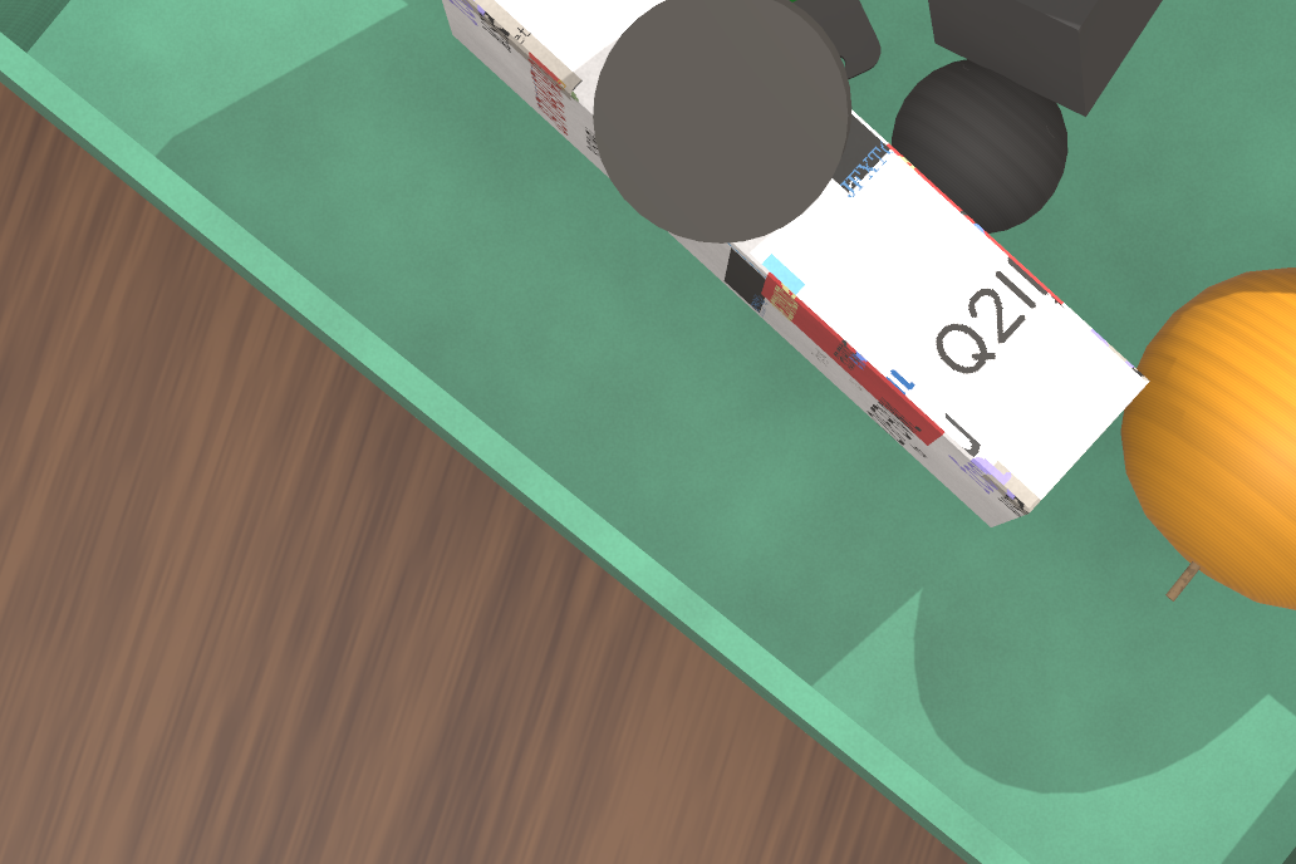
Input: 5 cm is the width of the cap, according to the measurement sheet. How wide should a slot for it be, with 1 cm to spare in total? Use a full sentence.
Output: It works out to 6 cm.
